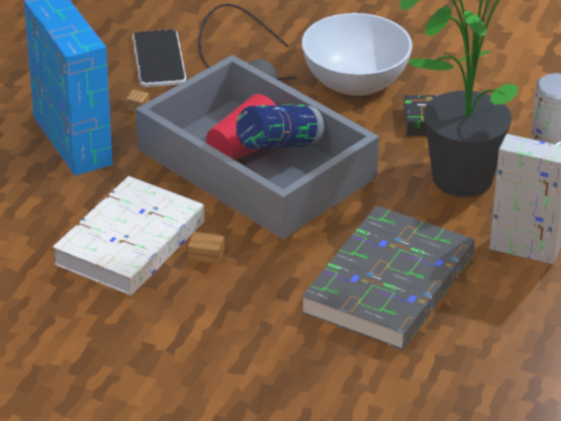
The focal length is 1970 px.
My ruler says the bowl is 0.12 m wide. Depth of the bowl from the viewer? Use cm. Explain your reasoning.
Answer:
Physical size = 12.0 cm (from the question)
Endpoints: (304, 54), (409, 54)
Apparent size = 409 − 304 = 105 px
Depth = focal length × physical size ÷ apparent size = 1970 × 12.0 ÷ 105 = 225.1 cm
